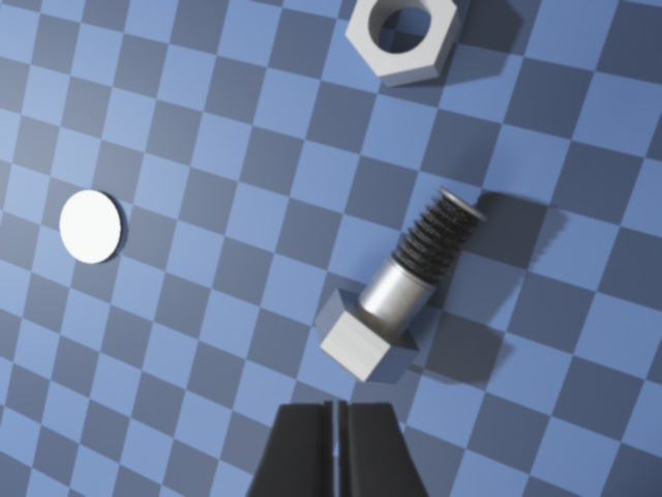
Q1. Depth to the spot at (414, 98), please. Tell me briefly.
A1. Approximately 6.1 inches.

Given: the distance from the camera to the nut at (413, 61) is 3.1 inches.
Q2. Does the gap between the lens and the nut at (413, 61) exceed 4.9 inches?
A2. no

